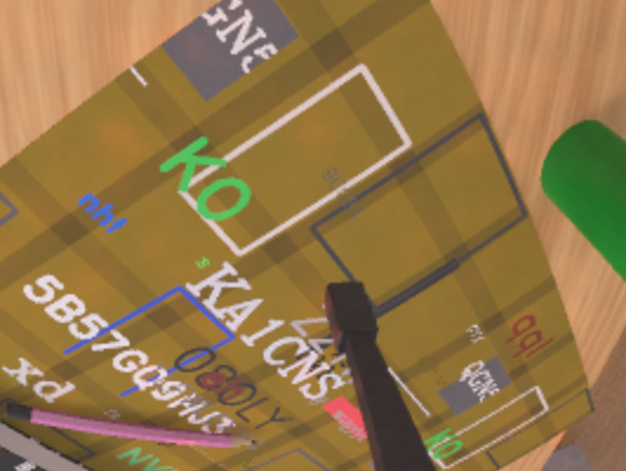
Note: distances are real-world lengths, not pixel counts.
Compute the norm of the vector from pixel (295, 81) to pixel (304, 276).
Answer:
8 centimetres
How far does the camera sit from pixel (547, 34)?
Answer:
20 centimetres
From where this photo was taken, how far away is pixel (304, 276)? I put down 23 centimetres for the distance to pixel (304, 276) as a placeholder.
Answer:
24 centimetres
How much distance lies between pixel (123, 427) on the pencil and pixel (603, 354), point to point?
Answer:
28 centimetres
